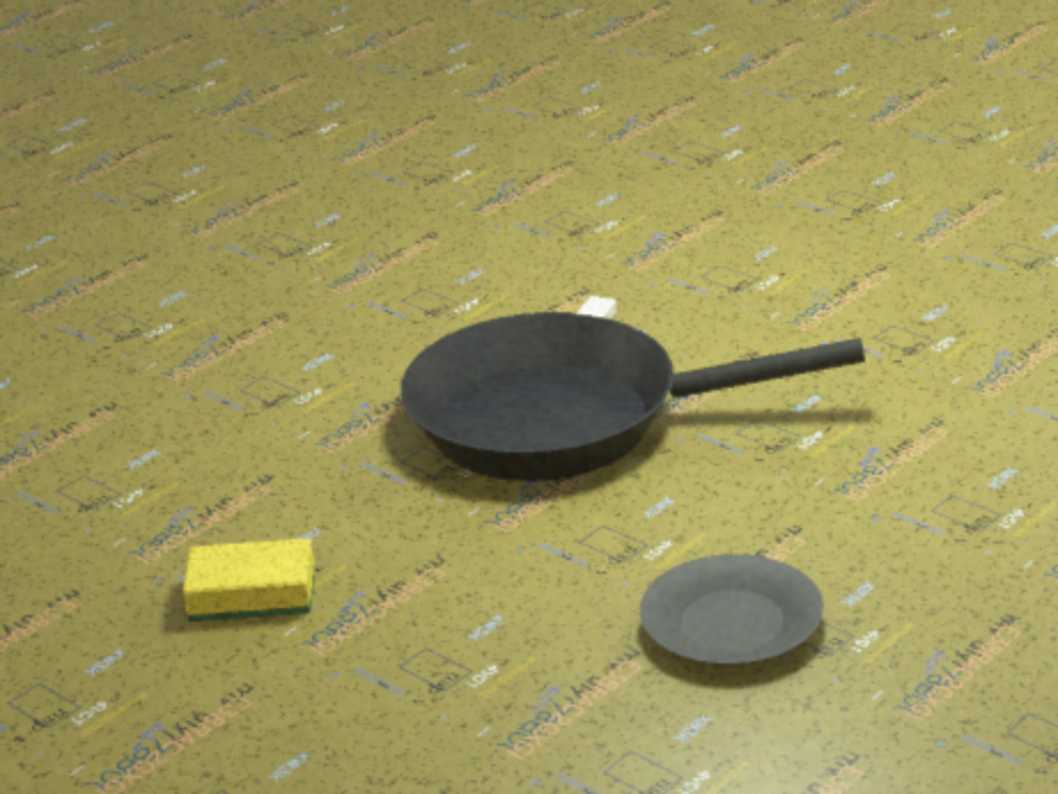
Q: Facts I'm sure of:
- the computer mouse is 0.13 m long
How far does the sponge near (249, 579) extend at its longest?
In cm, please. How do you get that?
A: Distance from the camera ≈ 178.6 cm
Edges: (183, 585), (314, 575)
Apparent size = √((314 − 183)² + (585 − 575)²) = 131 px
Focal length ≈ 2290 px
Actual size = distance from the camera × apparent size / focal length = 178.6 × 131 / 2290 = 10.2 cm
